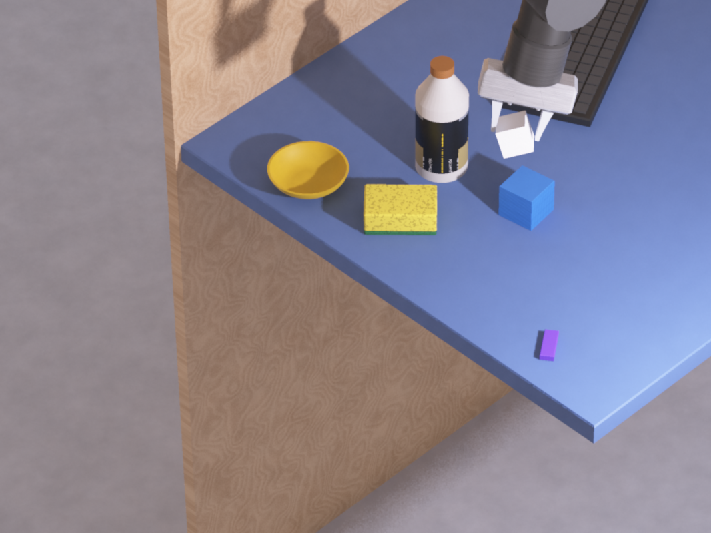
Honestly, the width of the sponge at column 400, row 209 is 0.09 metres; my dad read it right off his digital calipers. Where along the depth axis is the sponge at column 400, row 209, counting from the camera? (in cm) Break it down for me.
True size = 9.0 cm, as given
Edge pixels: (363, 210), (436, 210)
Size in pixels = 436 − 363 = 73 px
Focal length ≈ 3780 px
Distance from the camera = focal length × true size ÷ size in pixels = 3780 × 9.0 ÷ 73 = 466.0 cm
